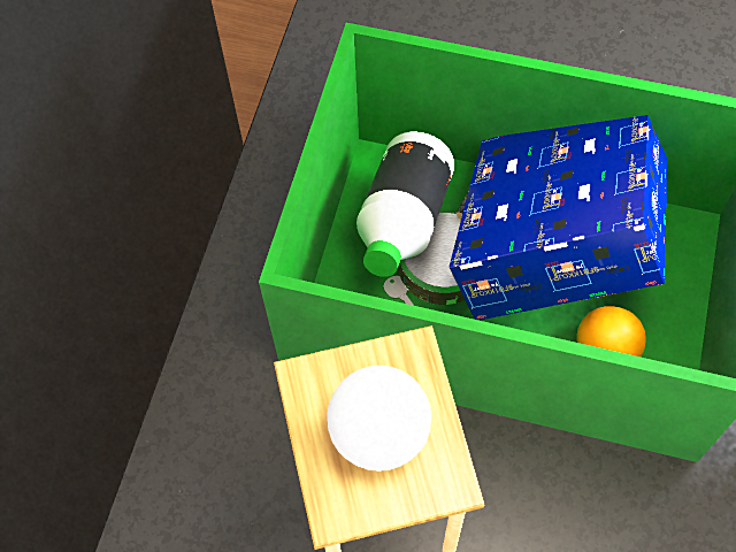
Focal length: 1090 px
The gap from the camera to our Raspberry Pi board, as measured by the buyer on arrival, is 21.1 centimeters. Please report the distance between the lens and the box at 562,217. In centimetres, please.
Approximately 87.2 cm
